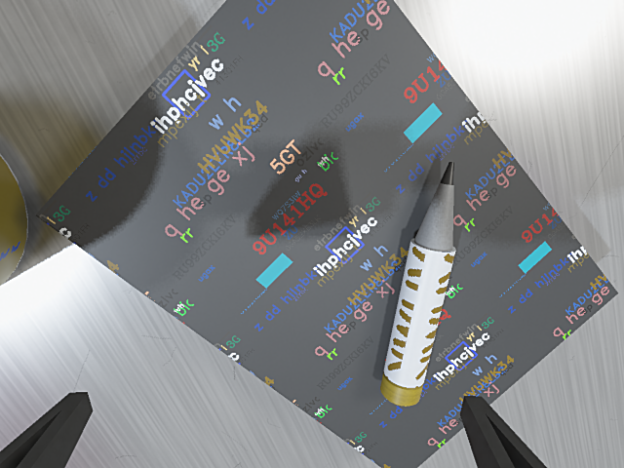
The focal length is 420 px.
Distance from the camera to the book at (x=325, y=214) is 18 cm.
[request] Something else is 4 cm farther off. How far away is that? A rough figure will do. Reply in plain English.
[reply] That would be 22 cm.
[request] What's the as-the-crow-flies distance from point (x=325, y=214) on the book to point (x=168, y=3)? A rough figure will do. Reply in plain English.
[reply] Taking depth into account, point (x=325, y=214) on the book and point (x=168, y=3) are 11 cm apart.
